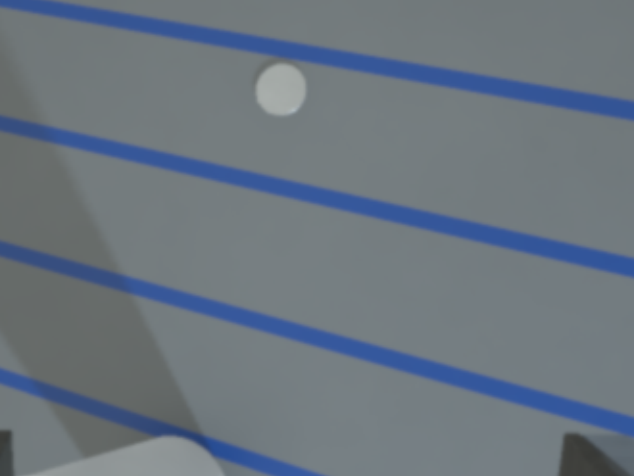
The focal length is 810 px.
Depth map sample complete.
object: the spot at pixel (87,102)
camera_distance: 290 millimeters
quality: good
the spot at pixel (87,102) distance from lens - 290 millimeters.
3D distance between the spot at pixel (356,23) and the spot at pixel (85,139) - 106 millimeters.
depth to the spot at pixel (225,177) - 279 millimeters.
